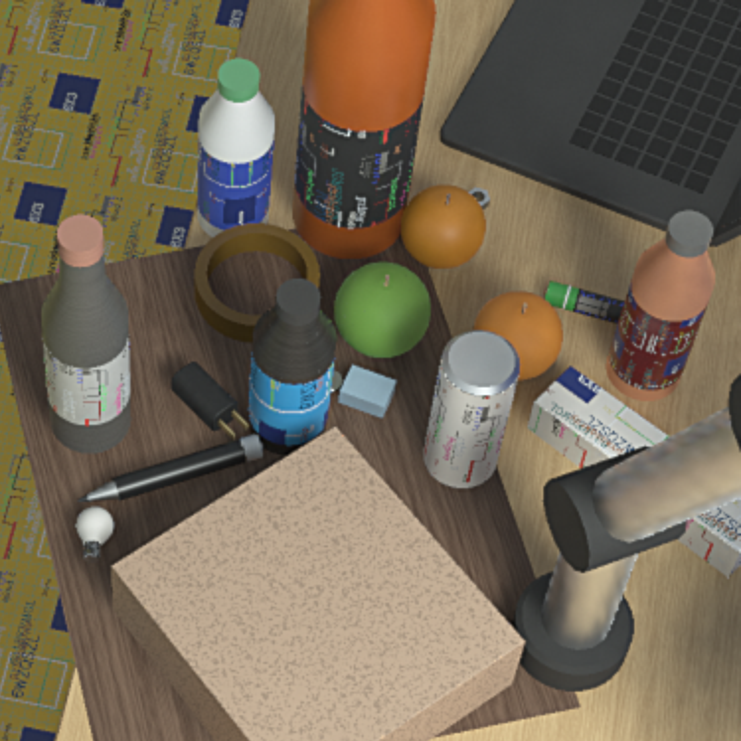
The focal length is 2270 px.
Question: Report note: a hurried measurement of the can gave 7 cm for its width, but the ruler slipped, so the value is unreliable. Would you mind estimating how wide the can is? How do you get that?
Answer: Depth ~ 155.8 cm
Edges: (433, 400), (506, 418)
Size in pixels = sqrt((506 - 433)**2 + (418 - 400)**2) = 75 px
Real size = depth * size in pixels / focal length = 155.8 * 75 / 2270 = 5.1 cm
